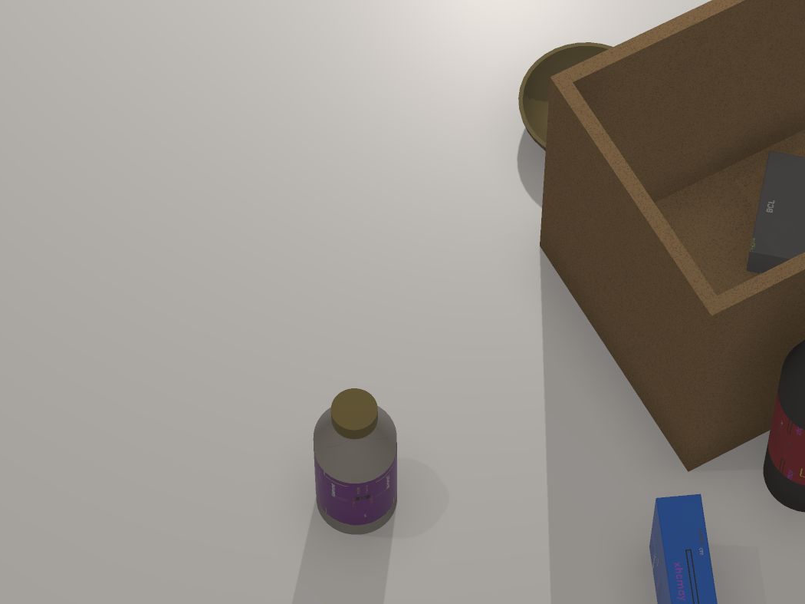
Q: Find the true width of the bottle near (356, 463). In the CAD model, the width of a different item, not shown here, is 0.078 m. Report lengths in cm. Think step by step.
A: Distance from the camera ≈ 240.1 cm
Endpoints: (314, 461), (396, 461)
Size in pixels = 396 - 314 = 82 px
Focal length ≈ 3710 px
True size = distance from the camera * size in pixels / focal length = 240.1 * 82 / 3710 = 5.3 cm
